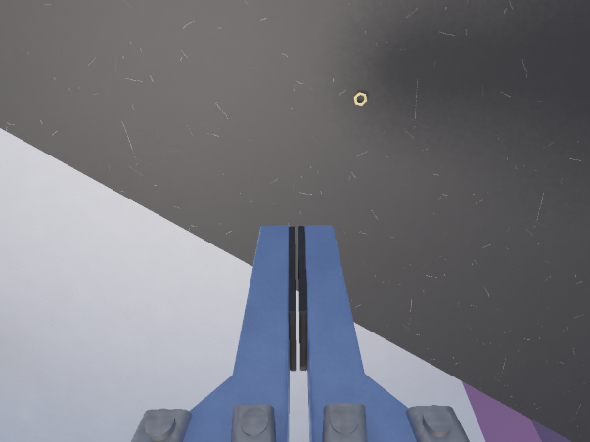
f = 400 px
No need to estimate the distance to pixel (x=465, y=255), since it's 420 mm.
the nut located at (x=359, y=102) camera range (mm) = 325
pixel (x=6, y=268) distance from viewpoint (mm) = 1364
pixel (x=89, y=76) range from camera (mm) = 315
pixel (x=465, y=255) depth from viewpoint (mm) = 420
